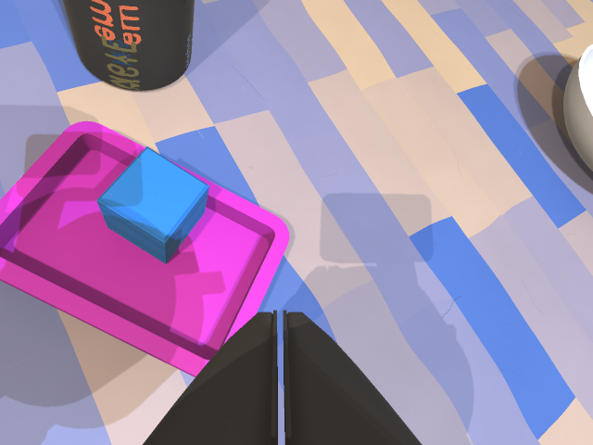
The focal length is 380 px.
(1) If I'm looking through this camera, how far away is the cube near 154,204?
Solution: 157 millimetres
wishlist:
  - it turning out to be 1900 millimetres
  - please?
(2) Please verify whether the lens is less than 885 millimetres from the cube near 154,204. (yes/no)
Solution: Yes
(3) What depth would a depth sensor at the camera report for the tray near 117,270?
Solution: 174 millimetres
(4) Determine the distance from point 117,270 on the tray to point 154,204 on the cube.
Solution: 43 millimetres
